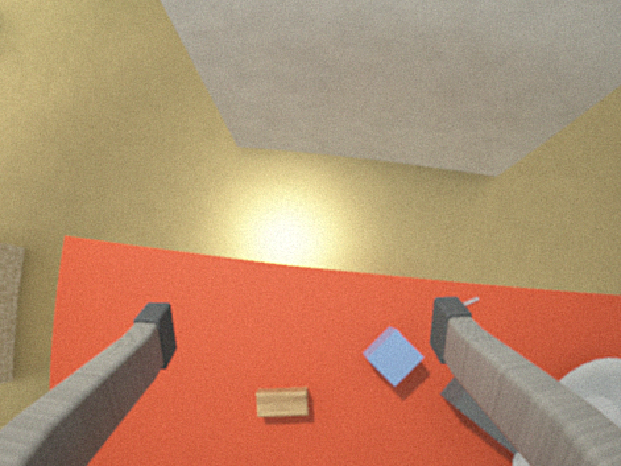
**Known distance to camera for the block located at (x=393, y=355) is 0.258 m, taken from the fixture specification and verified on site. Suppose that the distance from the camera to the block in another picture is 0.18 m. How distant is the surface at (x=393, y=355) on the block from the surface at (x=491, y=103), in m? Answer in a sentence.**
Measured in 3D, the distance from the surface at (x=393, y=355) on the block to the surface at (x=491, y=103) is 0.477 m.

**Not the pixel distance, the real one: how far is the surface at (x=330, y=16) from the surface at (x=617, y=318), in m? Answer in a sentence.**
The surface at (x=330, y=16) and the surface at (x=617, y=318) are 0.419 m apart.

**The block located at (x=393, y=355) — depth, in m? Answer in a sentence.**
The distance from the camera to the block located at (x=393, y=355) is 0.258 m.

